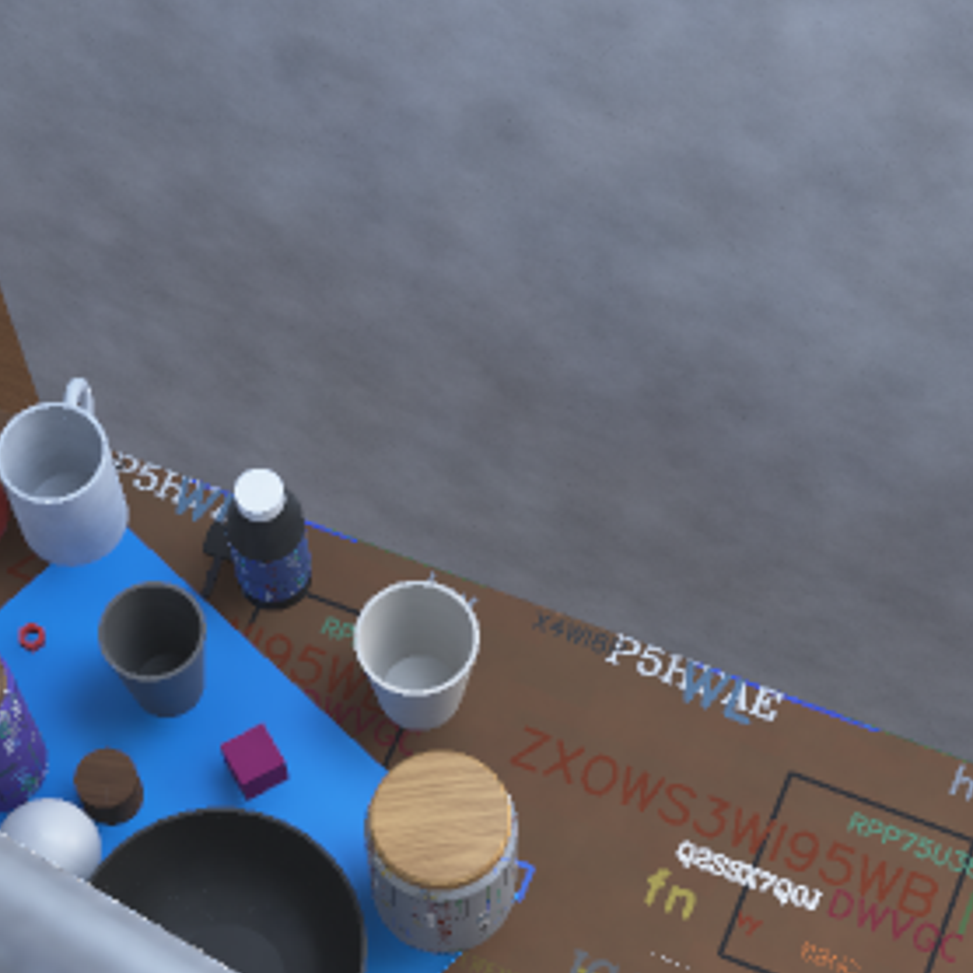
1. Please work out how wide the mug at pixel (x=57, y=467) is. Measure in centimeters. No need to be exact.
7
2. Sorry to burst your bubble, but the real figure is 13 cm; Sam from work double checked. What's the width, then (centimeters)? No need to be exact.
13
